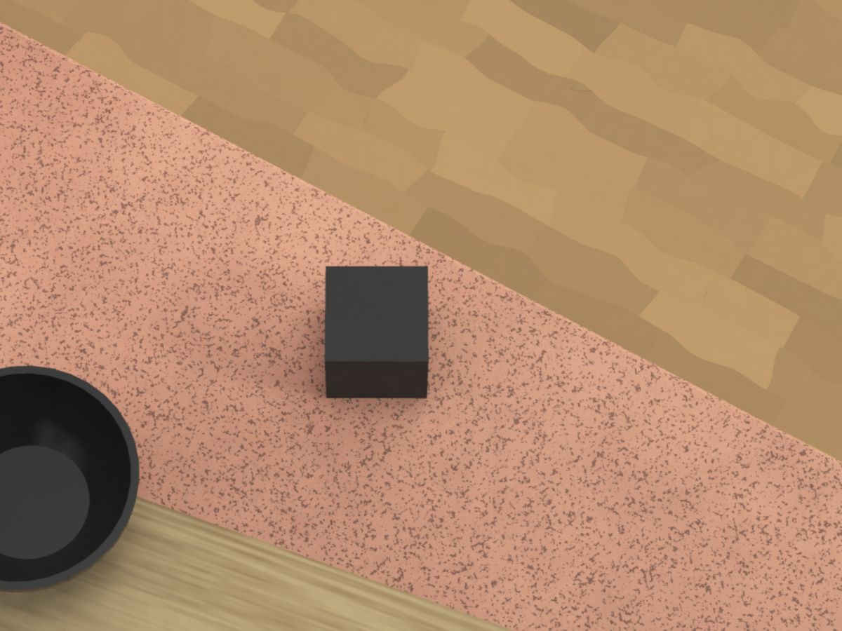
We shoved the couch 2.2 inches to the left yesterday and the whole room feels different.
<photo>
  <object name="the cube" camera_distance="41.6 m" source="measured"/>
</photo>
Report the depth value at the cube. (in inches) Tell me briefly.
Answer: It looks closer to 41.6 inches, so I'd double-check that 41.6 m.
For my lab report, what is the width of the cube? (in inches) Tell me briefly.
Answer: It's about 1.5 inches across.
